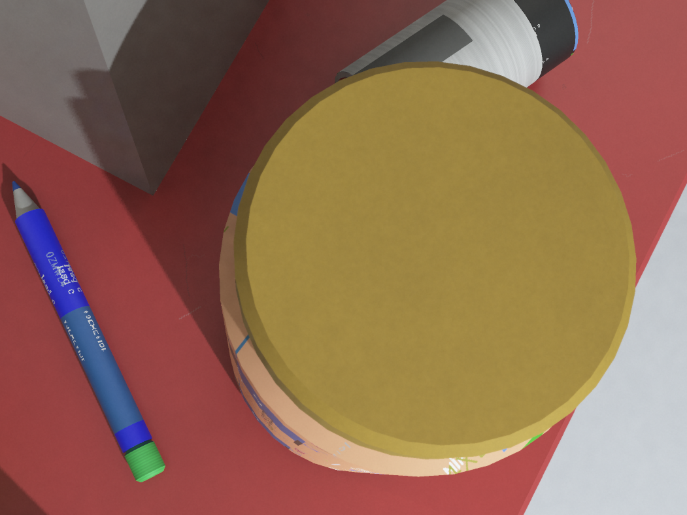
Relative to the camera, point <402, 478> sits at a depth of 24.9 cm.
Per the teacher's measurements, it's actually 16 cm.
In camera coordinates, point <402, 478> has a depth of 16 cm.
